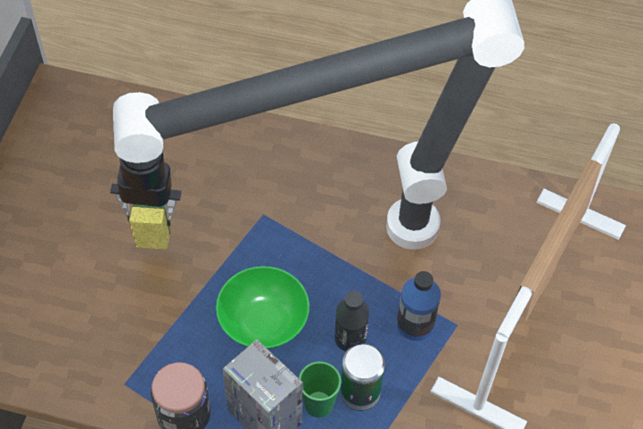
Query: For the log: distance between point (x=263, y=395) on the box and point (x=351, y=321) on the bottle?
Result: Approximately 0.22 meters
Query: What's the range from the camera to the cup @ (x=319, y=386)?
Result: Approximately 1.87 meters
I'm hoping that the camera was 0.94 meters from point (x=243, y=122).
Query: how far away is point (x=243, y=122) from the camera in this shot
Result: Approximately 2.19 meters
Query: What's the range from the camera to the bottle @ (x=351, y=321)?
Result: Approximately 1.85 meters
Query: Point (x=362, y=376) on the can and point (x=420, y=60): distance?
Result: Approximately 0.5 meters
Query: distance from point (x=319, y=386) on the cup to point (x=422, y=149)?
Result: Approximately 0.42 meters
